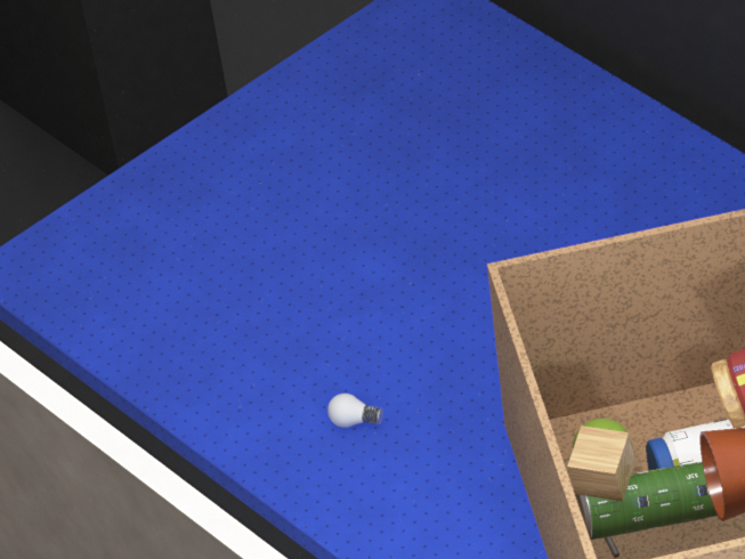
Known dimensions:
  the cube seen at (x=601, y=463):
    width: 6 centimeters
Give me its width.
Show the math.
Real span: about 6.0 cm (your figure)
So the width is 6.0 cm.
